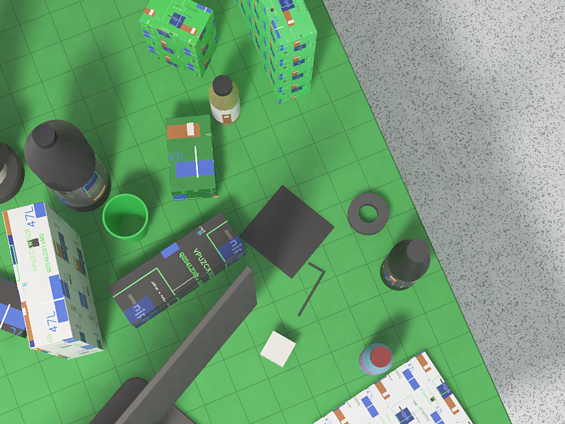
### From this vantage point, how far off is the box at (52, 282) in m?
About 1.39 m.

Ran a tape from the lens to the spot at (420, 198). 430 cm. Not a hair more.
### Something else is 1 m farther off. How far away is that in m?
5.3 m.

